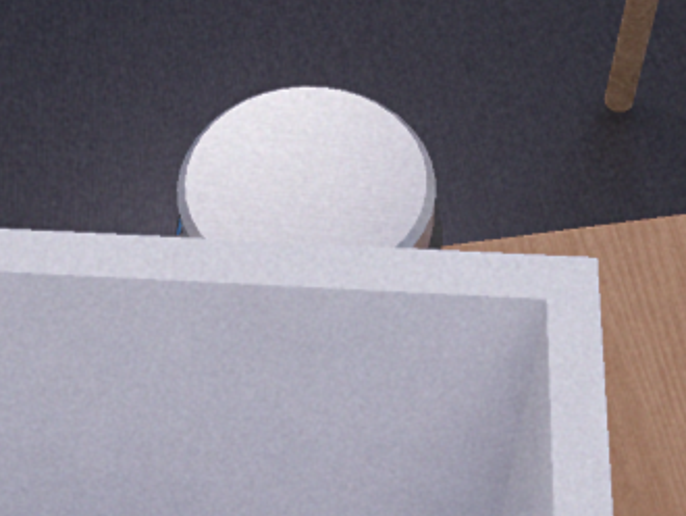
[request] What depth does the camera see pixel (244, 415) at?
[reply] 26.5 centimetres
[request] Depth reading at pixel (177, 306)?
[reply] 23.3 centimetres
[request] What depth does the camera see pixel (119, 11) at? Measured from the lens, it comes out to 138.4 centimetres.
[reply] 138.4 centimetres
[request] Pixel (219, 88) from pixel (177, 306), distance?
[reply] 110.9 centimetres
